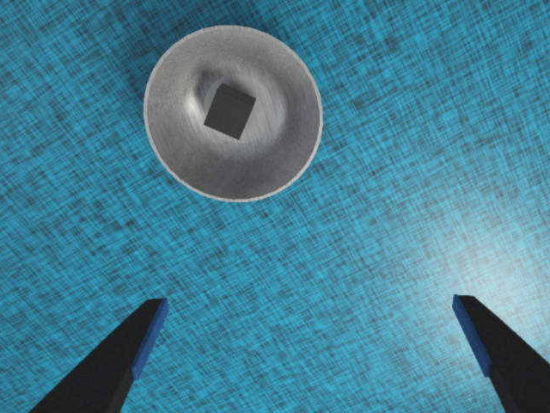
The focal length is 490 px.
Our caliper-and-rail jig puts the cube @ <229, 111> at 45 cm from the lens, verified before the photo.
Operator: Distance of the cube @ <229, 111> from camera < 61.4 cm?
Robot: yes
